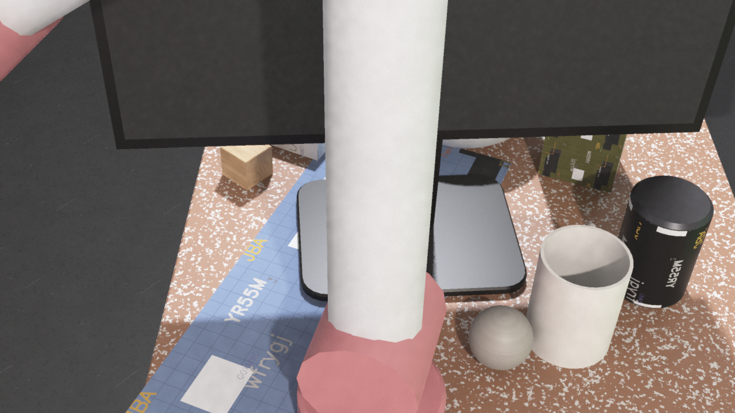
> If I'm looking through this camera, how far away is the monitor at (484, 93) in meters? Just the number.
0.865
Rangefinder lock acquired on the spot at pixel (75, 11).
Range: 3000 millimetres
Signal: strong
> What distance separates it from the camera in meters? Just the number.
3
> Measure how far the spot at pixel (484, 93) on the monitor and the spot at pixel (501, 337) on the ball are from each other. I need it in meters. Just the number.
0.219
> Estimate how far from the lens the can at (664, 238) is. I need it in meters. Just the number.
0.865
